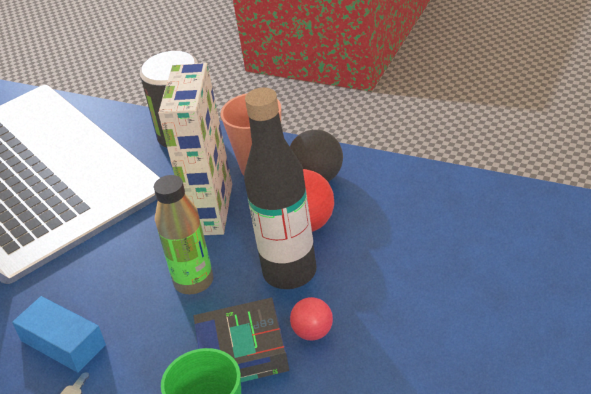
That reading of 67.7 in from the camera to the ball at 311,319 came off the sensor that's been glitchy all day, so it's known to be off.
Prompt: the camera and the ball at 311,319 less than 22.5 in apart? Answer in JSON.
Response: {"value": false}

